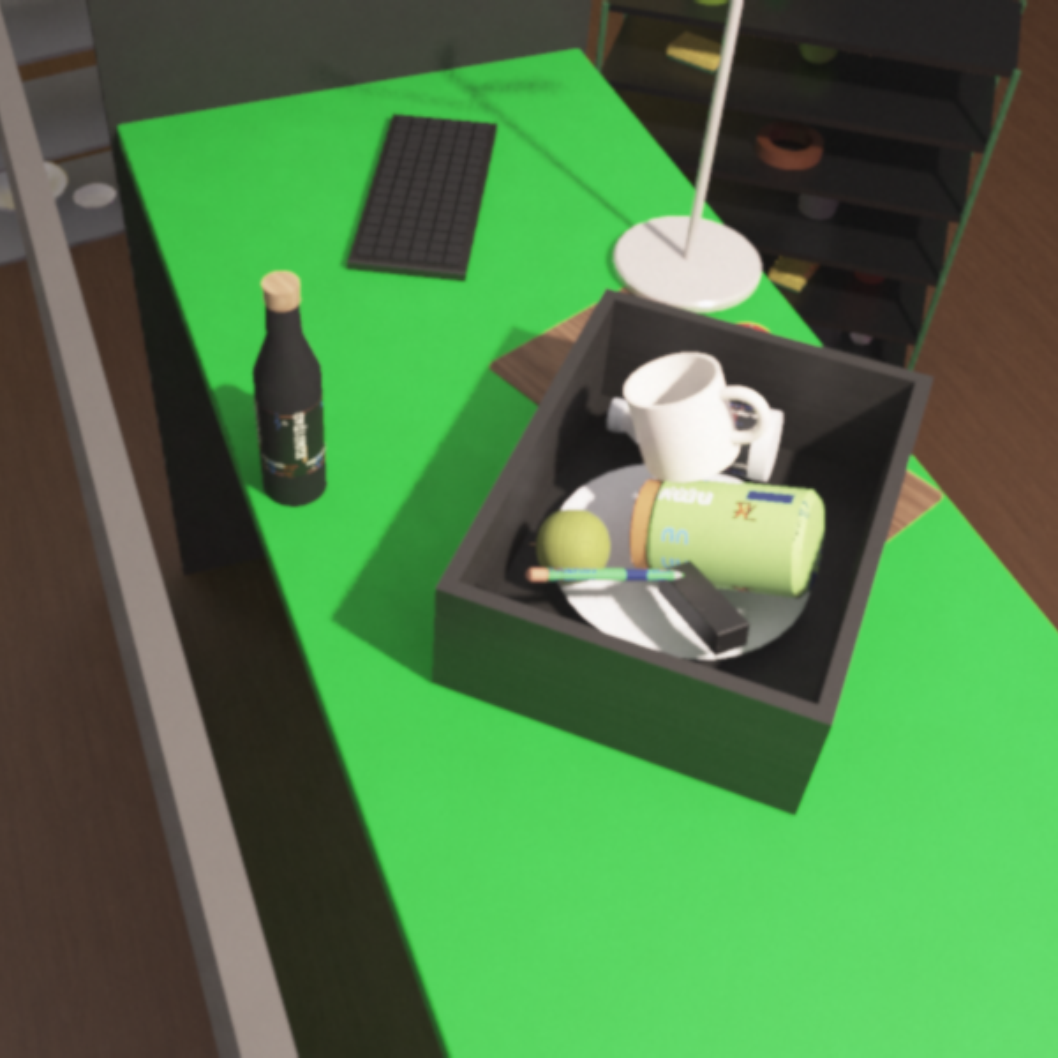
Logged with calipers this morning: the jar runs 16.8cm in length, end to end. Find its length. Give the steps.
True span ≈ 16.8 cm (your figure)
Answer: 16.8 cm
